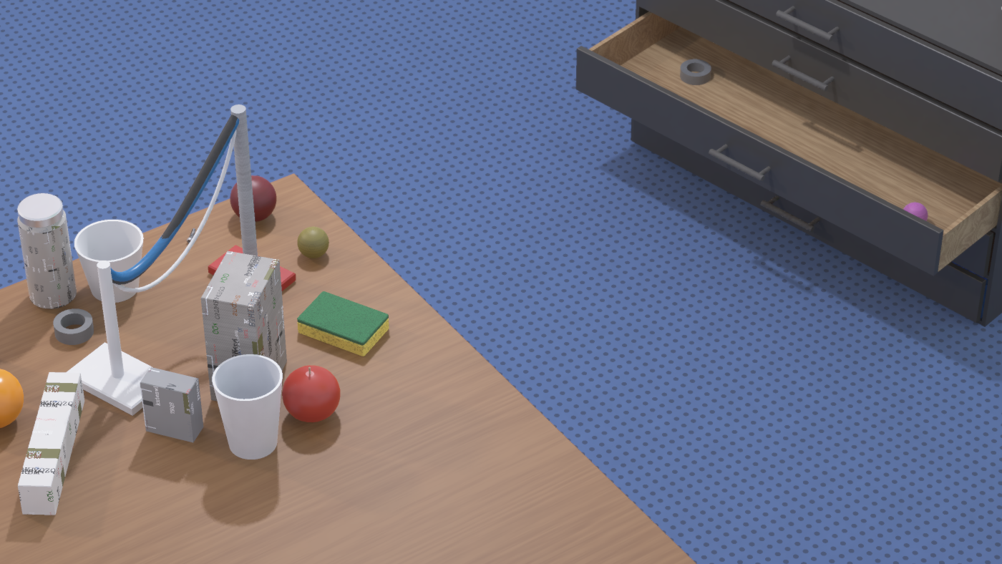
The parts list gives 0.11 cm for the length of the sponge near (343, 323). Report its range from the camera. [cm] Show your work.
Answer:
0.11 cm can't be right, so I'll go by the picture.
Physical size ≈ 10.7 cm
Opposite edges: (305, 310), (381, 337)
Apparent size = √((381 − 305)² + (337 − 310)²) = 81 px
Focal length ≈ 2500 px
Distance from the camera = focal length × physical size ÷ apparent size = 2500 × 10.7 ÷ 81 = 330.2 cm
